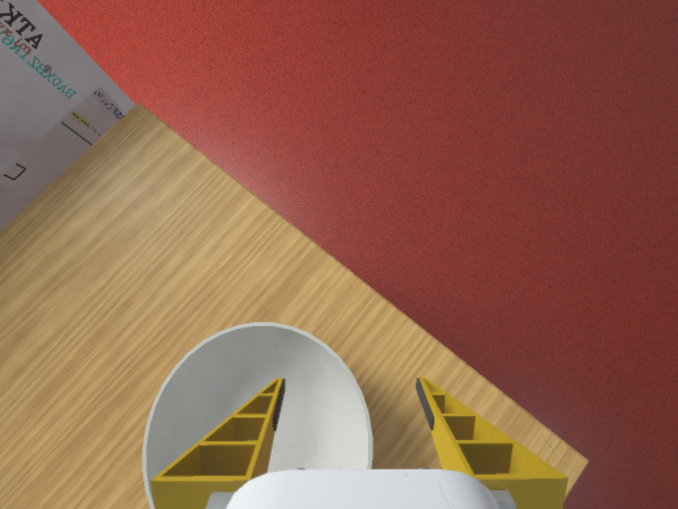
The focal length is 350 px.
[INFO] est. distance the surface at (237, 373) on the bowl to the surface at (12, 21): 47.2 cm
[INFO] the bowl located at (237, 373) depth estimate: 31.1 cm
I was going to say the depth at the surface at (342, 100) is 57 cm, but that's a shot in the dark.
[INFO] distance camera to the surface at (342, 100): 145.1 cm
